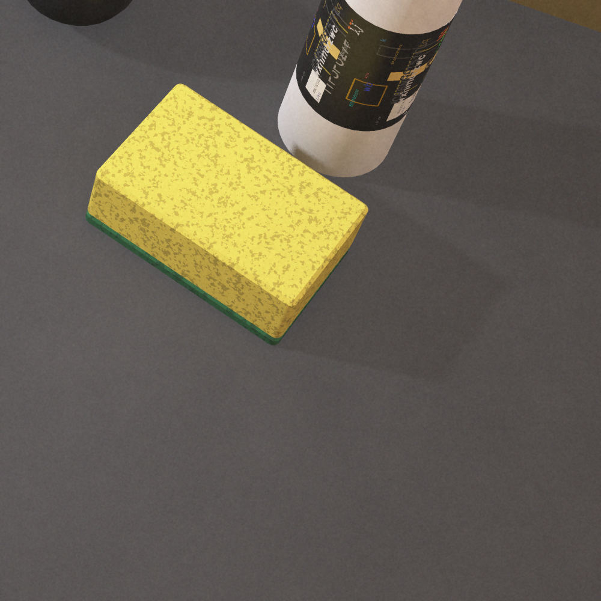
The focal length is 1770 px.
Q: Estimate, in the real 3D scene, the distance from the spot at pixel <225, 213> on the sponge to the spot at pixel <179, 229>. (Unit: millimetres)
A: About 24 mm.
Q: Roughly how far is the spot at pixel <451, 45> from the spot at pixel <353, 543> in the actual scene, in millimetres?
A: Approximately 302 mm.
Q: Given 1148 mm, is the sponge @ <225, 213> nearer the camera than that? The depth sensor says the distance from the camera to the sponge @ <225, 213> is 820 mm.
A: Yep.
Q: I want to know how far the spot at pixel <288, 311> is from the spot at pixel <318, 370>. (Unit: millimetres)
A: Straight line: 41 mm.
